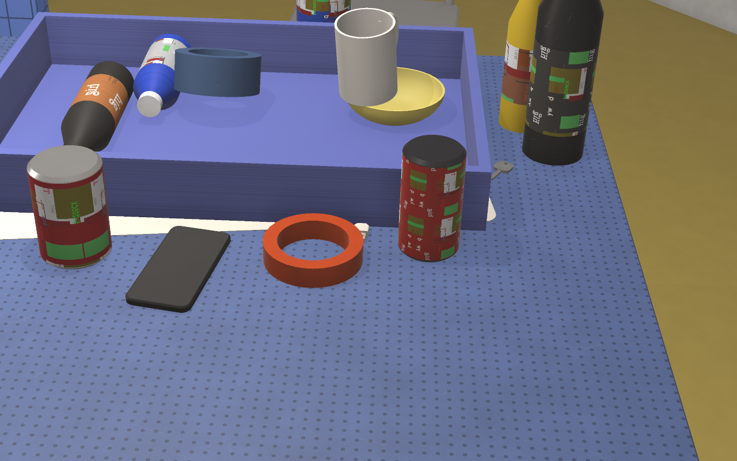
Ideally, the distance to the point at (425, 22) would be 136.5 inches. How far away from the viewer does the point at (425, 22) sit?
115.2 inches

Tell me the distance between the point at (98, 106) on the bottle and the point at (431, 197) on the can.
17.8 inches

